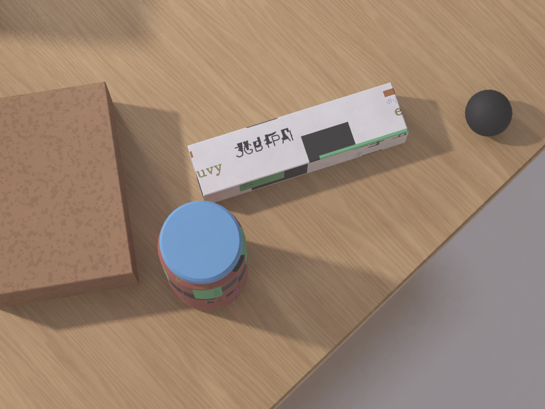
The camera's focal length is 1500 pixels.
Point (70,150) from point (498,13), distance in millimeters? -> About 392 millimeters.
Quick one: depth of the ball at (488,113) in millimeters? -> About 1253 millimeters.
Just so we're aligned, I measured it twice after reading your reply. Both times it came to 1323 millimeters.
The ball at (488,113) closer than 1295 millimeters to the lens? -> No.
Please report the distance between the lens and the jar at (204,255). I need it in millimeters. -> About 1188 millimeters.
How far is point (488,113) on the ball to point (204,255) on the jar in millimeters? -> About 304 millimeters.
